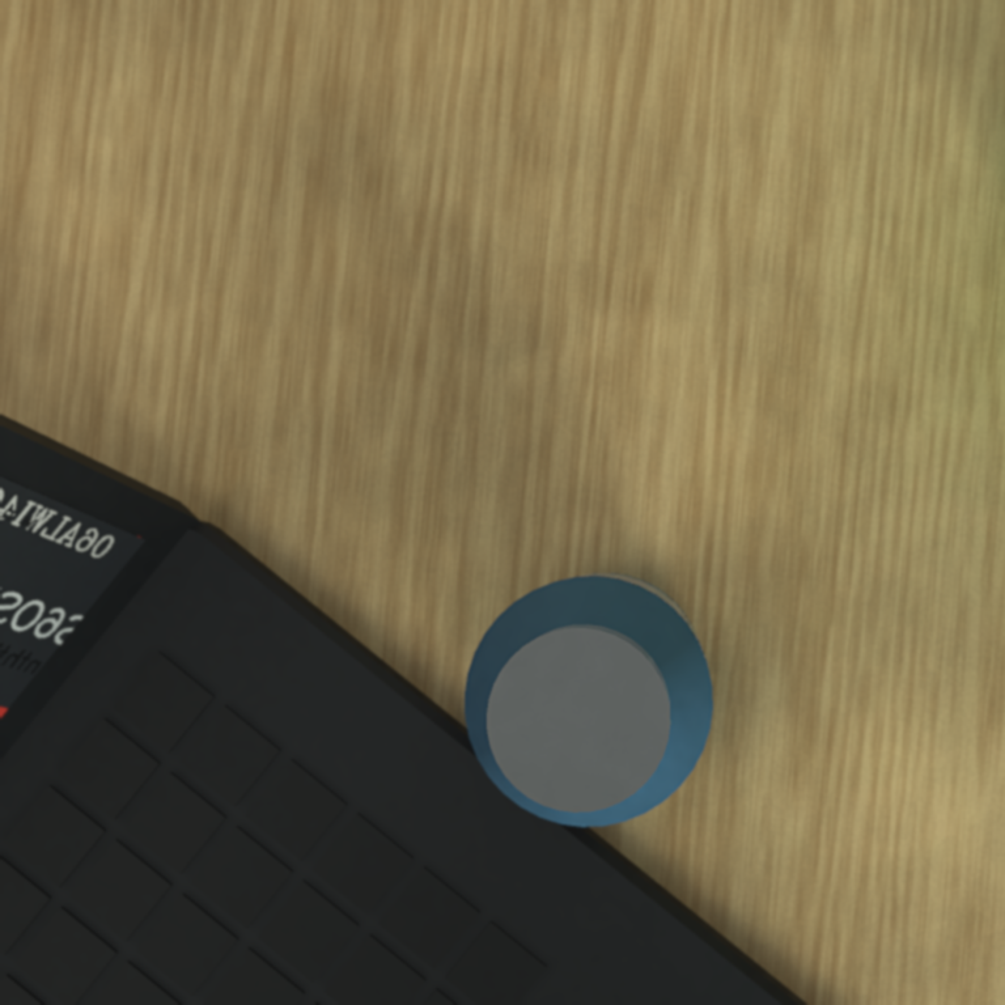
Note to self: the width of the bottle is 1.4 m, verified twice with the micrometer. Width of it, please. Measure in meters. I think there's been a mix-up: it looks like 0.045 m, not 1.4 m.
